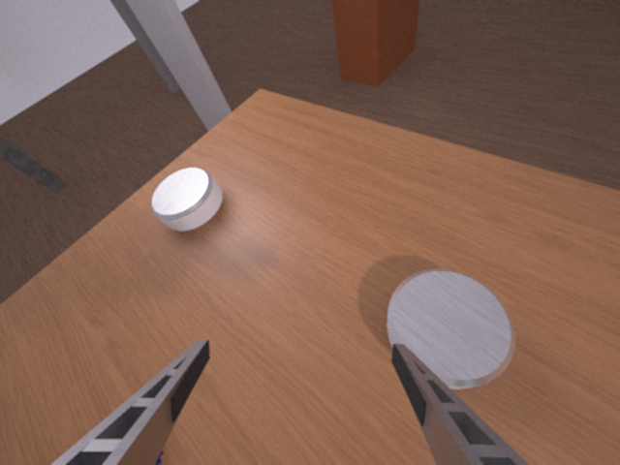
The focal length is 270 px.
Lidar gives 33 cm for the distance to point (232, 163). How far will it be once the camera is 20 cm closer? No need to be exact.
13 cm
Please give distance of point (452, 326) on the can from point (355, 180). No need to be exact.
16 cm
